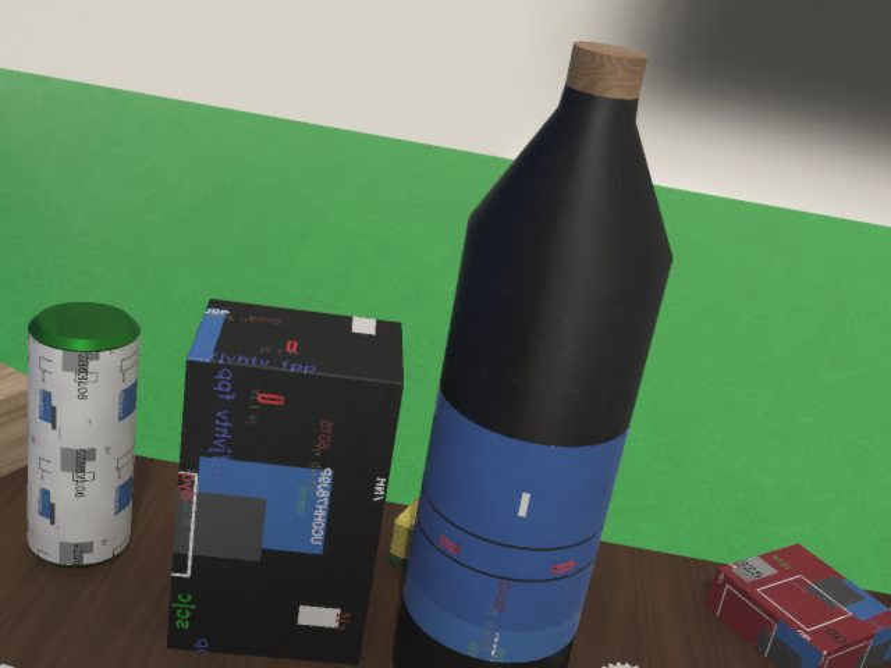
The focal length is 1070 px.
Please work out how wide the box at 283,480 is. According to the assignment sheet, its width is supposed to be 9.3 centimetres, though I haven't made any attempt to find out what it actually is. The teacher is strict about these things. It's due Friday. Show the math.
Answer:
Distance from the camera ≈ 48.6 cm
Edge pixels: (179, 472), (386, 491)
Apparent span = √((386 − 179)² + (491 − 472)²) = 208 px
True span = distance from the camera × apparent span ÷ focal length = 48.6 × 208 ÷ 1070 = 9.4 cm
